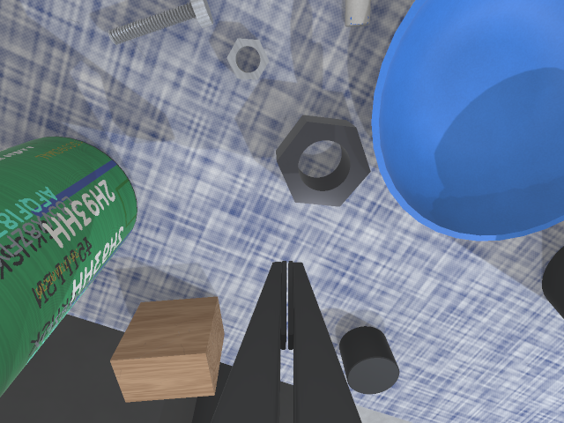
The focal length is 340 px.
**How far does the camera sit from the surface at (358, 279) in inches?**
8.2 inches

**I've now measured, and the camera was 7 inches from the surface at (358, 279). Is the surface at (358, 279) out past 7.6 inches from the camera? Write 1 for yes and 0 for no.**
0

